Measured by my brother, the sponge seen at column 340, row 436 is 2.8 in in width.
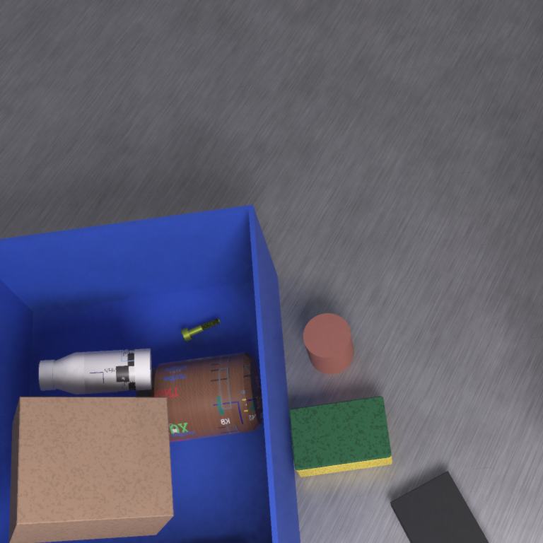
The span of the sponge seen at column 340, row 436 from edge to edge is 2.8 in.
